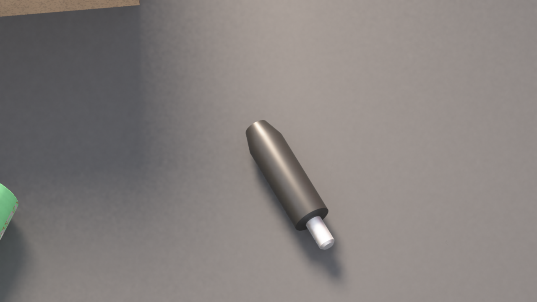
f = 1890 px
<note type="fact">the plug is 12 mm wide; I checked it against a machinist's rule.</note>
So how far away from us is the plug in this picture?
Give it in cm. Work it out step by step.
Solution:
Real size = 1.2 cm, as given
Edge pixels: (275, 195), (307, 175)
Size in pixels = √((307 − 275)² + (195 − 175)²) = 38 px
Depth = focal length × real size ÷ size in pixels = 1890 × 1.2 ÷ 38 = 59.7 cm
